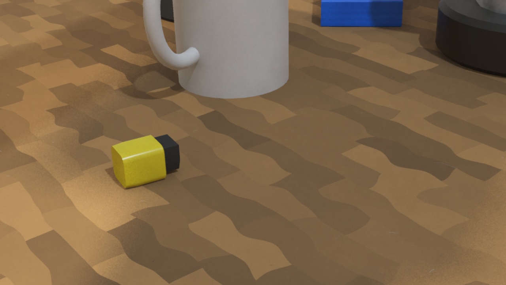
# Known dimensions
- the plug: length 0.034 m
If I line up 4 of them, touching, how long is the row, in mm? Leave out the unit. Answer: 136
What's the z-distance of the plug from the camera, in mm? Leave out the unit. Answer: 361
